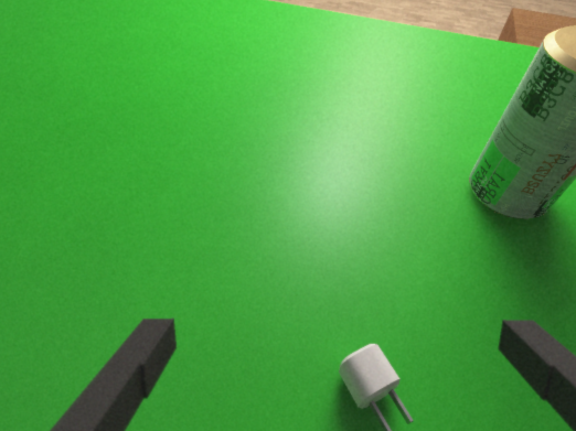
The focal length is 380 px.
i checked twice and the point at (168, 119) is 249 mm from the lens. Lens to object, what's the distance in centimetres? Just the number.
24.9
